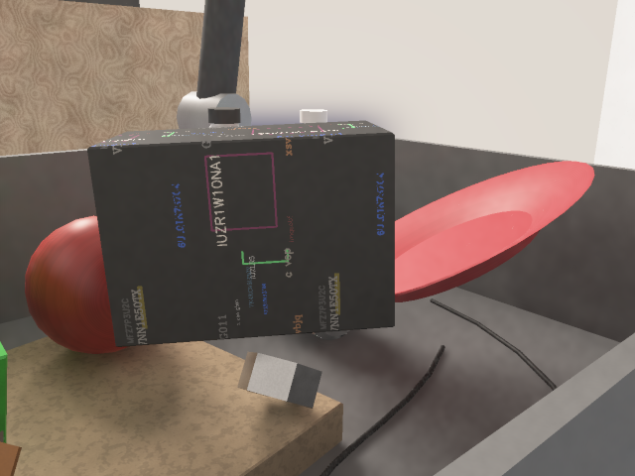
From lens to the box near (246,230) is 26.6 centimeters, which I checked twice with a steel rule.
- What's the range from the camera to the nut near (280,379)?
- ~29.7 centimeters
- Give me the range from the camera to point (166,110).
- ~113 centimeters
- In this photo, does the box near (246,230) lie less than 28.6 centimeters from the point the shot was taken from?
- yes
